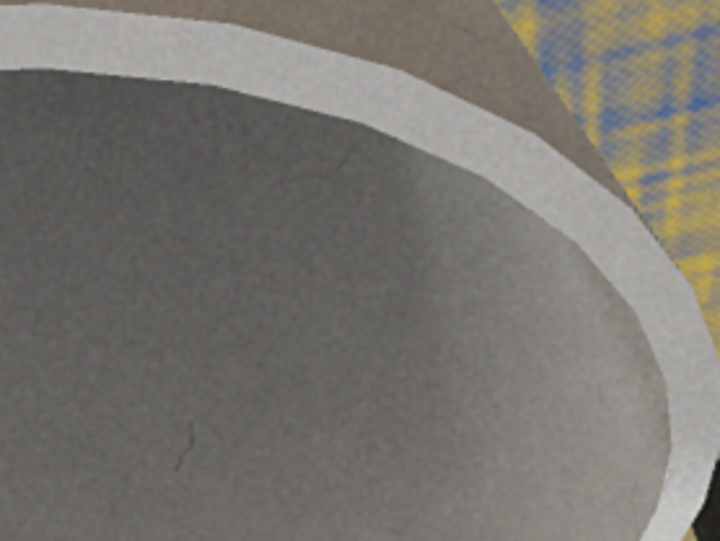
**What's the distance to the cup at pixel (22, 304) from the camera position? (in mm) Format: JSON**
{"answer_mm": 135}

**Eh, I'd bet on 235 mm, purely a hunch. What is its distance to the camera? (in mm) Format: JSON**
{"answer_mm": 135}

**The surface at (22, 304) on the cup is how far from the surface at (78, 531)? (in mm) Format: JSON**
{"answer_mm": 30}

